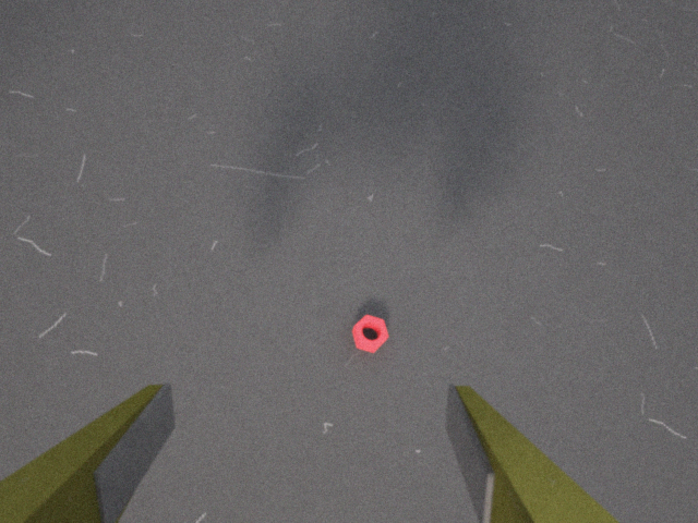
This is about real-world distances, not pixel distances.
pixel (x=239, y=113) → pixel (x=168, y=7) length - 10 centimeters
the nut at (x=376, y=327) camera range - 19 centimeters
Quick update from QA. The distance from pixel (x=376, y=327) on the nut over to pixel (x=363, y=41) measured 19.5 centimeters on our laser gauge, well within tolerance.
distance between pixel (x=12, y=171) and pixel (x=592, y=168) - 30.6 centimeters
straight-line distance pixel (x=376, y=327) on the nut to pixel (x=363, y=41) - 19.5 centimeters
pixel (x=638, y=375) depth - 19.9 centimeters
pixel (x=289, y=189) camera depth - 22 centimeters
